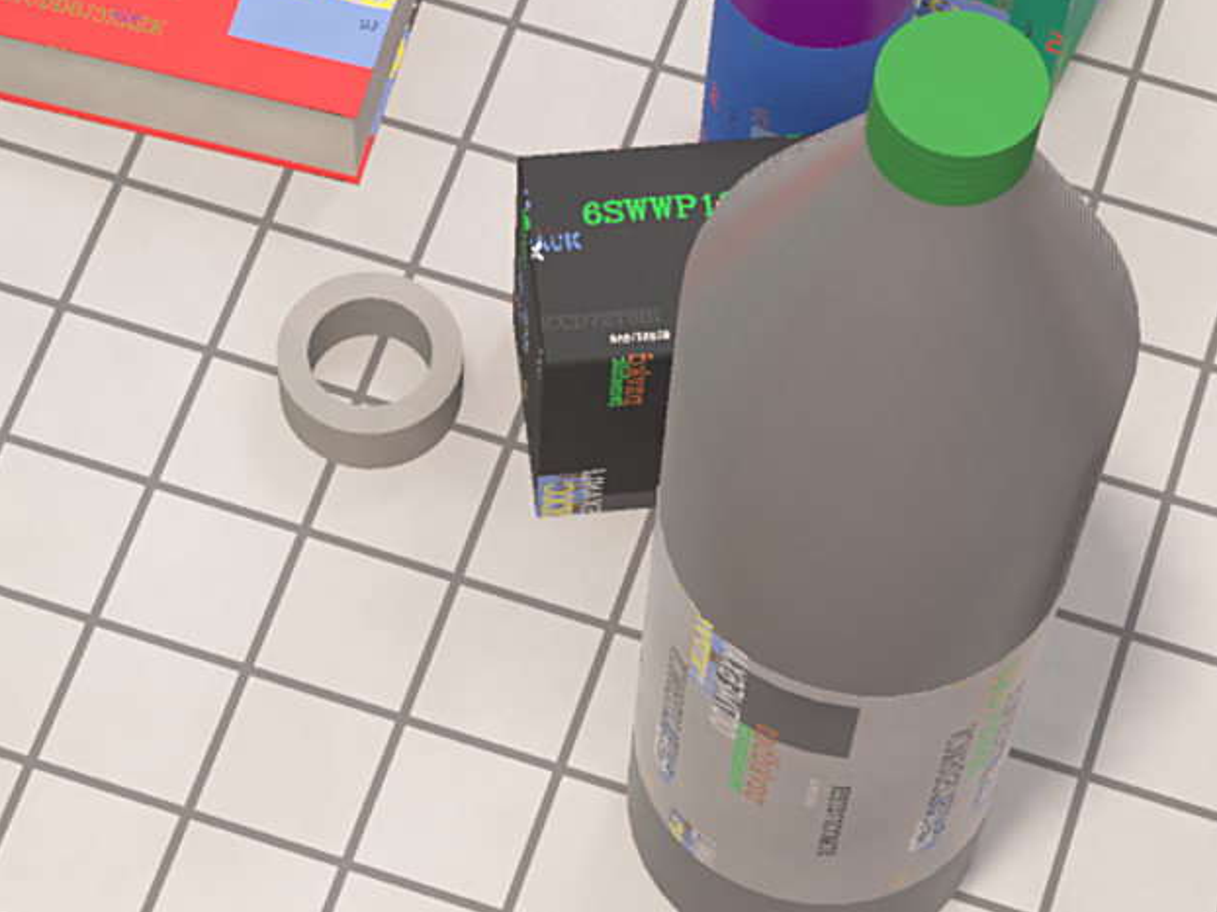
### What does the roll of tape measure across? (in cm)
4.7

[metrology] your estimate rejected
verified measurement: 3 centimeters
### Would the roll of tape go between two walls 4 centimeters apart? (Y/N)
Y

